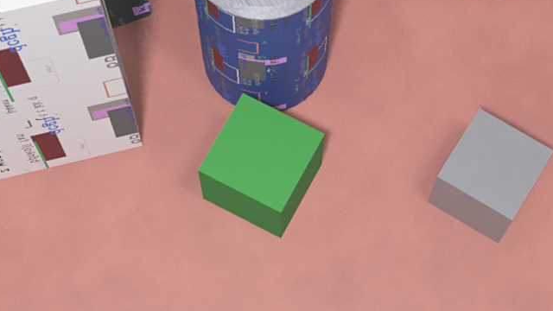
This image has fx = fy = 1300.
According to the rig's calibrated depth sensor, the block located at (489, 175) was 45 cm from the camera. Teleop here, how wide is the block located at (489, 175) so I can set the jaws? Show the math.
Depth = 45.0 cm (your figure)
Edges: (451, 153), (526, 197)
Size in pixels = √((526 - 451)² + (197 - 153)²) = 87 px
Physical size = depth × size in pixels / focal length = 45.0 × 87 / 1300 = 3.0 cm
